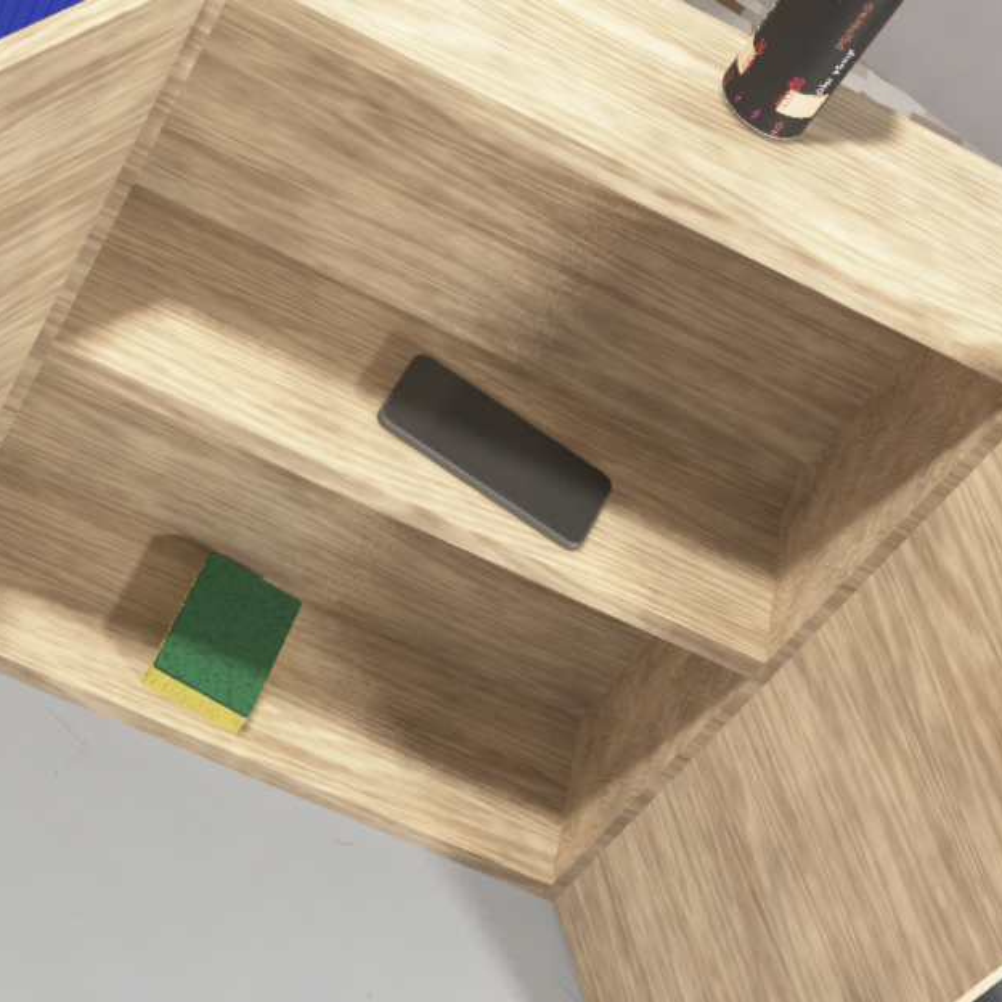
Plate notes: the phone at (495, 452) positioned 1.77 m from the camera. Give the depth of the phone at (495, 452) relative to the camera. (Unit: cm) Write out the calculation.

Distance from the camera = 177.0 cm (from the question)
Answer: 177.0 cm
